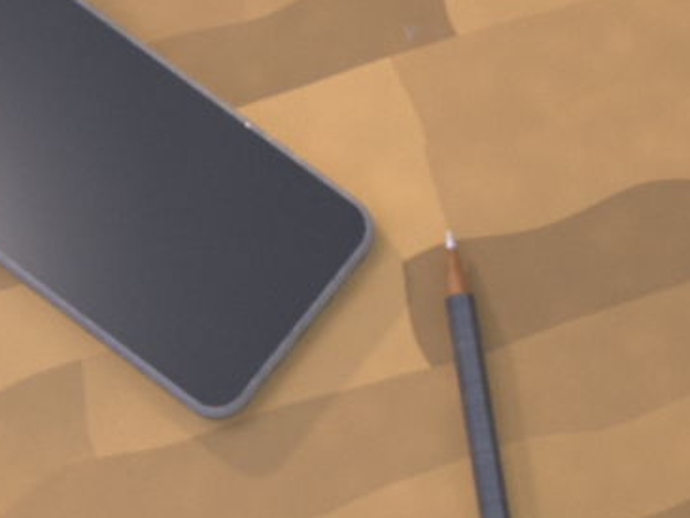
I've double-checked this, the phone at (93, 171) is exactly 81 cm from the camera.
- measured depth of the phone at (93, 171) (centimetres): 81
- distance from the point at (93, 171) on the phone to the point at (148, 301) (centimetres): 4.1
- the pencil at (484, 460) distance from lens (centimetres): 78.5
